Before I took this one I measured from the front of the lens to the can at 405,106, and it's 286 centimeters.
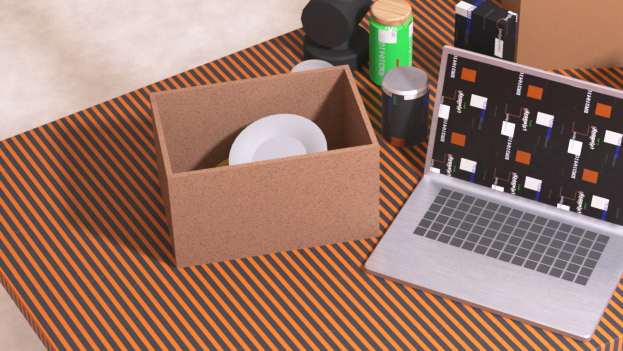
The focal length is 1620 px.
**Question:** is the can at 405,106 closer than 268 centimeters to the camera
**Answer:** nope

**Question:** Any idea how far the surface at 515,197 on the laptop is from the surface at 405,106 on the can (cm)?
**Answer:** 26 centimeters

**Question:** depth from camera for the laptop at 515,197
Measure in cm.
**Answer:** 278 centimeters

